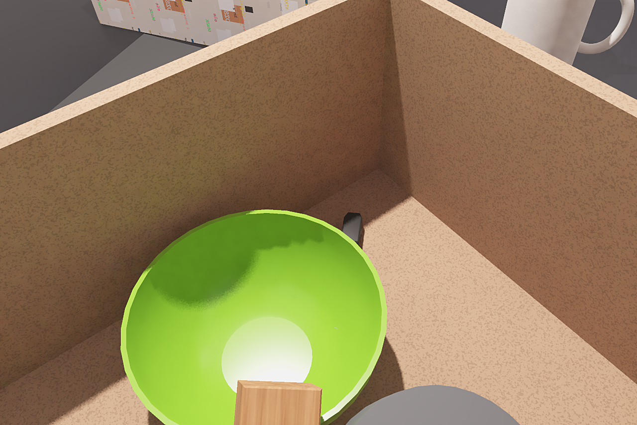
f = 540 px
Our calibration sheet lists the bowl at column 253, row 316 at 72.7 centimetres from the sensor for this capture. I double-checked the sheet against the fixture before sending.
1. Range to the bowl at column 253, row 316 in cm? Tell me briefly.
72.7 cm, going by the figure you gave.
